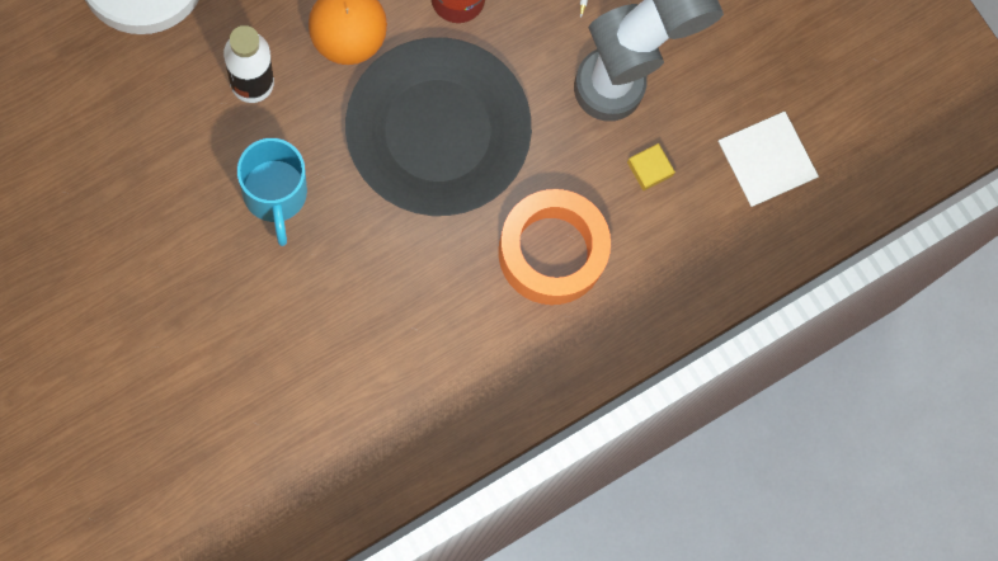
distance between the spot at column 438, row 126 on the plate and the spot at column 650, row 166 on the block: 0.23 m.
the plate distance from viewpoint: 2.05 m.
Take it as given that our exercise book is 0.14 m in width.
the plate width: 0.2 m.
